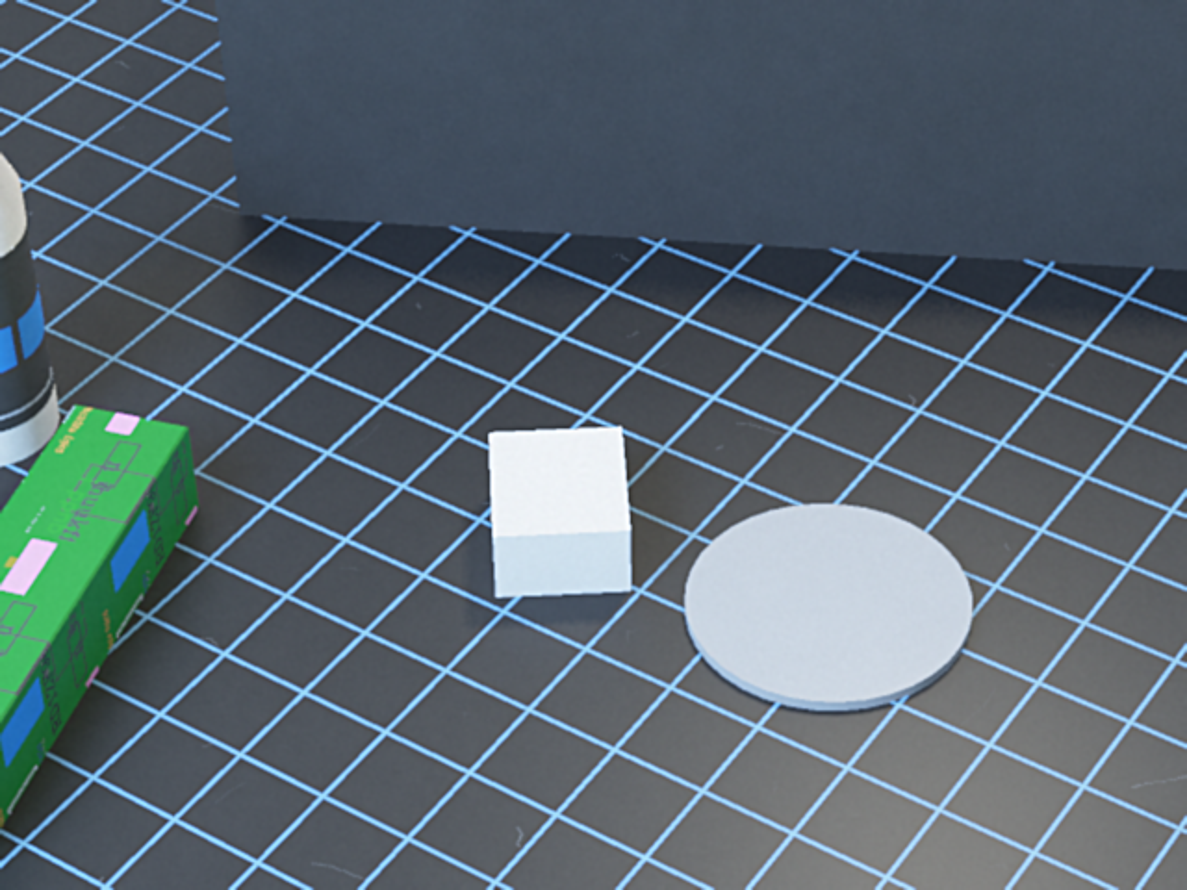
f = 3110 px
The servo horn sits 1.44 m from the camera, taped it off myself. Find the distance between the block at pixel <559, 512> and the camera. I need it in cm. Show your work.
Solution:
Actual size ≈ 4.5 cm
Endpoints: (494, 515), (627, 509)
Size in pixels = √((627 - 494)² + (515 - 509)²) = 133 px
Depth = focal length × actual size / size in pixels = 3110 × 4.5 / 133 = 105.2 cm
